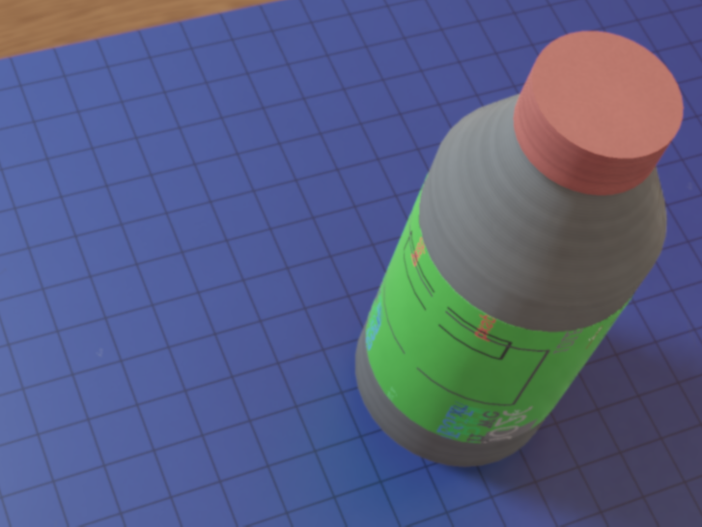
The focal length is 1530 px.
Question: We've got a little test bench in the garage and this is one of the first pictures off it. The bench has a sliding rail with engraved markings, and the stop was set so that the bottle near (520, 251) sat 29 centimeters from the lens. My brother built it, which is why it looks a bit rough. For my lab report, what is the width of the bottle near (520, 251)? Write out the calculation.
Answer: Distance from the camera = 29.0 cm, as given
Edges: (425, 179), (619, 313)
Size in pixels = √((619 - 425)² + (313 - 179)²) = 236 px
Real size = distance from the camera · size in pixels / focal length = 29.0 · 236 / 1530 = 4.5 cm
